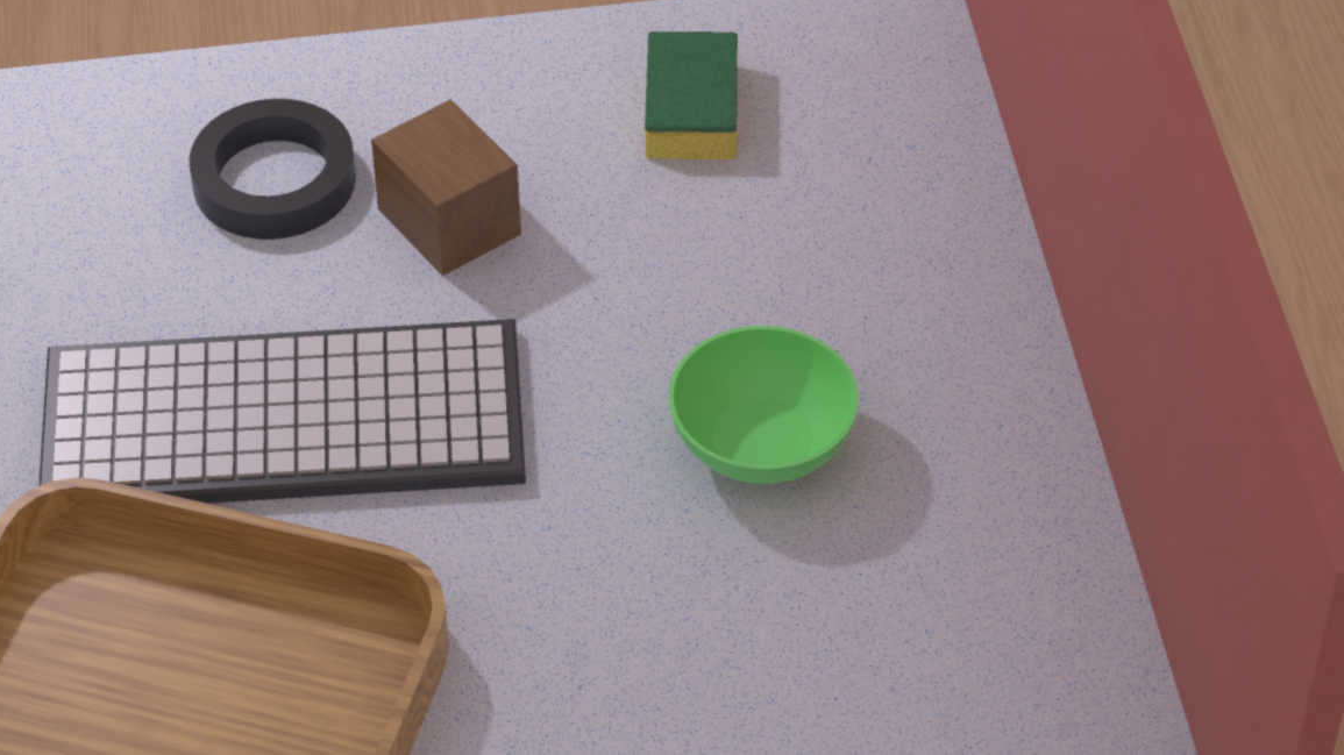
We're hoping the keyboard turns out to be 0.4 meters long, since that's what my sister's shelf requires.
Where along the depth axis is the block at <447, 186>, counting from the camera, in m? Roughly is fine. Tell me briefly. Looks like 2.2 meters.
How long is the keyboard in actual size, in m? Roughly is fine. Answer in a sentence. My estimate is 0.3 meters.
